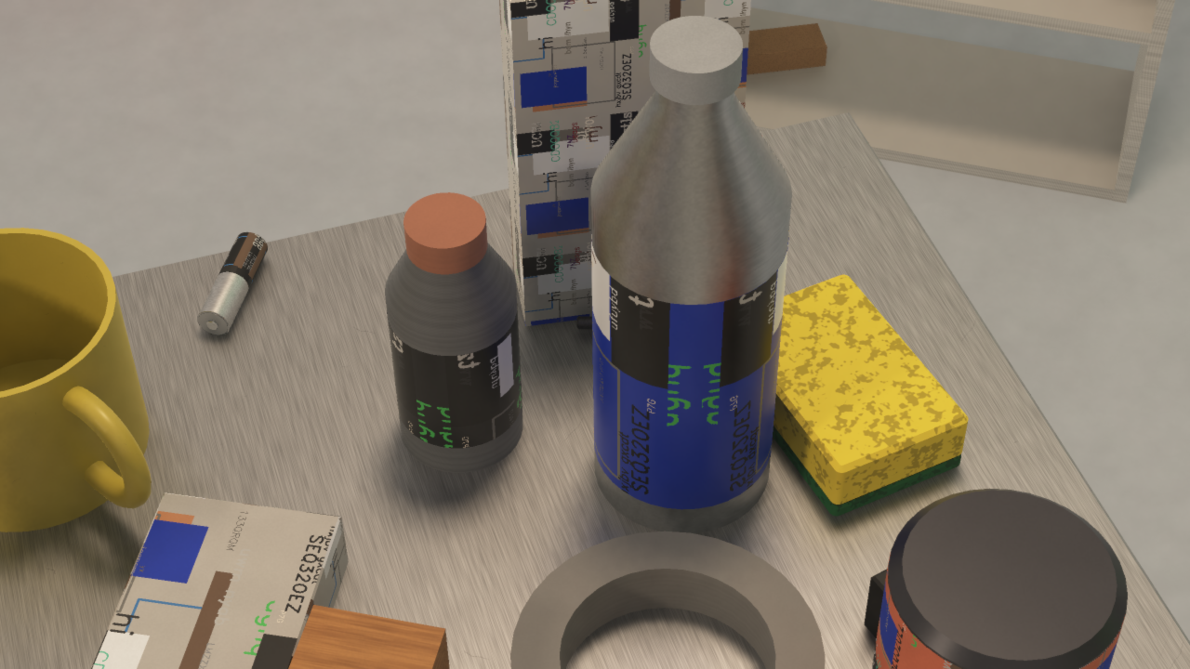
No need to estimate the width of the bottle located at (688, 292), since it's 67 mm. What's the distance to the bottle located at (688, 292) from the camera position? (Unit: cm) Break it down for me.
True span ≈ 6.7 cm (your figure)
Opposite edges: (591, 274), (785, 274)
Apparent span = 785 − 591 = 194 px
Focal length ≈ 2040 px
Depth = focal length × true span ÷ apparent span = 2040 × 6.7 ÷ 194 = 70.5 cm
